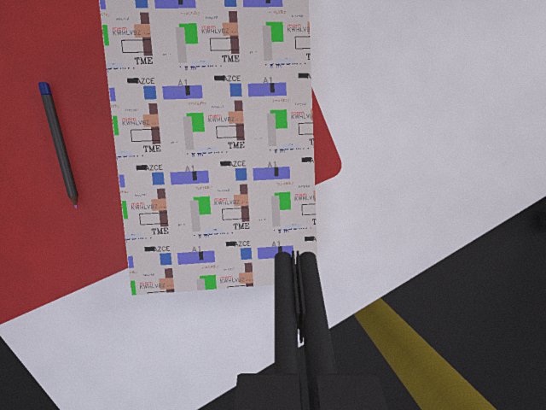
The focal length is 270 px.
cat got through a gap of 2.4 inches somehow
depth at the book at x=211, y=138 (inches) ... 8.8
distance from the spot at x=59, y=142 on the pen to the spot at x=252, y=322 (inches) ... 9.9
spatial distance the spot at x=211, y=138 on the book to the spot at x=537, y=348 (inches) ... 59.2
